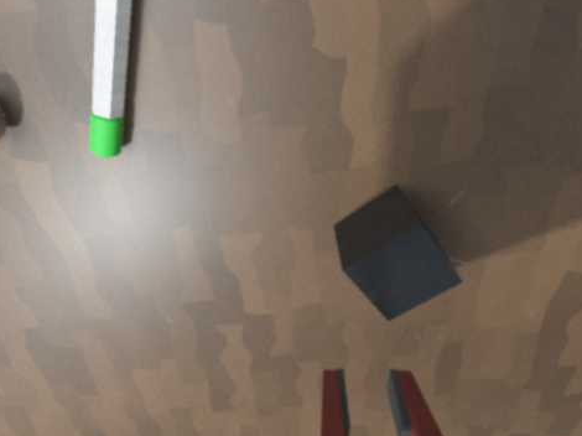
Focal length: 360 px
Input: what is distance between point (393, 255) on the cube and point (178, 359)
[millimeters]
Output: approx. 116 millimetres
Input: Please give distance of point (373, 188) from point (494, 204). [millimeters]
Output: approx. 44 millimetres
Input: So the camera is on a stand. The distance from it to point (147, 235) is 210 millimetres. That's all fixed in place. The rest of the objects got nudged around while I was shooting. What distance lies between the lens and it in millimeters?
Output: 210 millimetres
